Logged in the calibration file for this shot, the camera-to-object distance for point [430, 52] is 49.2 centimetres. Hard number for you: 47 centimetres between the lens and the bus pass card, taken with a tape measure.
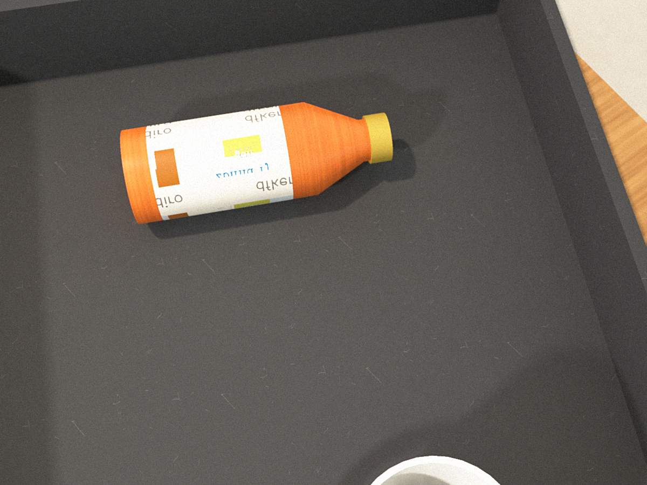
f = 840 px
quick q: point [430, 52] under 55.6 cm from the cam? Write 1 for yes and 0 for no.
1
